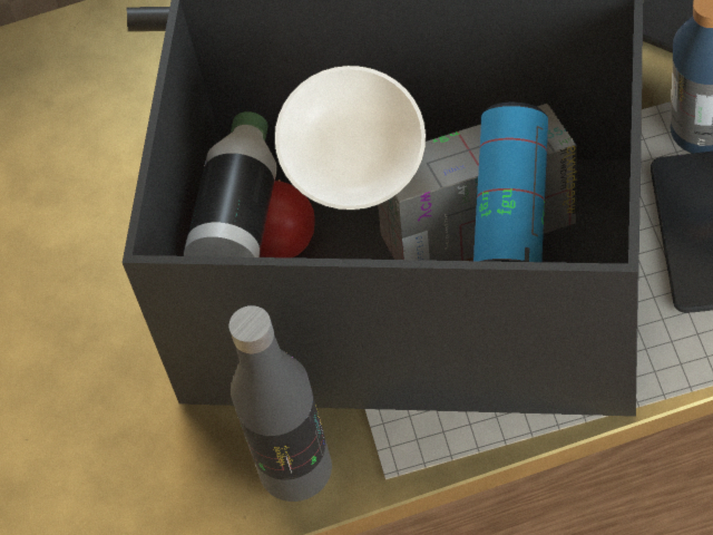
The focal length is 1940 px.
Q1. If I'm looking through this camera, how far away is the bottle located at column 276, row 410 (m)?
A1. About 1.45 metres.

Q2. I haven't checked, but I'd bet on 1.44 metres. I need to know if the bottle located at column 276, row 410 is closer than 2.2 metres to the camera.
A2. Yep.

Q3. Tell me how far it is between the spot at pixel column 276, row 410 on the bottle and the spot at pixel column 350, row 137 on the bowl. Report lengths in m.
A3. About 0.24 metres.

